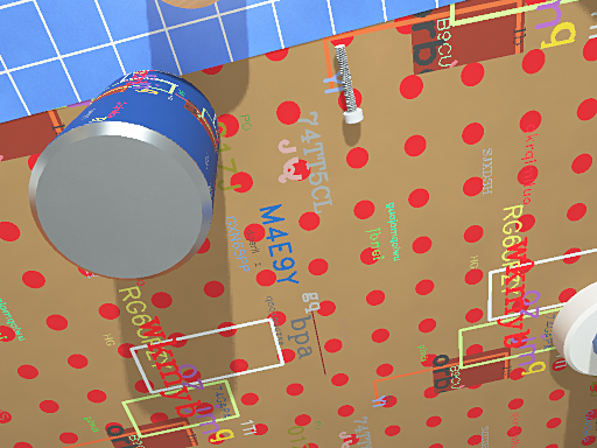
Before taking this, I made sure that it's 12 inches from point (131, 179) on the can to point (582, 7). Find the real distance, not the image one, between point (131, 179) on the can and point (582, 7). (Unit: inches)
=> 12 inches.
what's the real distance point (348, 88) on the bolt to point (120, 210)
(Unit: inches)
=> 7 inches.
